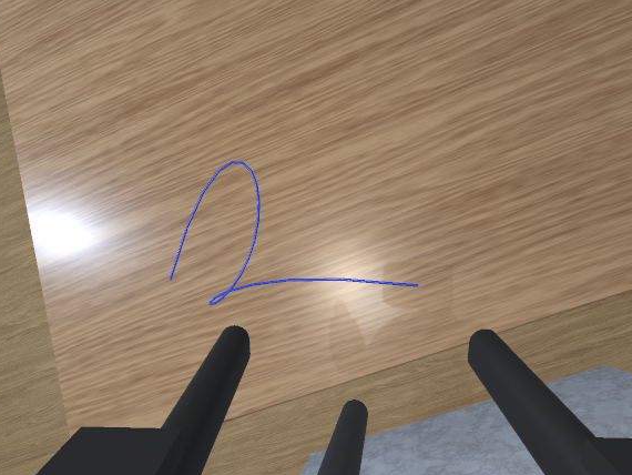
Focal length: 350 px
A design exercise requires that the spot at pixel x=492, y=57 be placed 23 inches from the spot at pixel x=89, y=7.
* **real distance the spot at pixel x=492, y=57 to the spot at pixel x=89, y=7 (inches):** 22
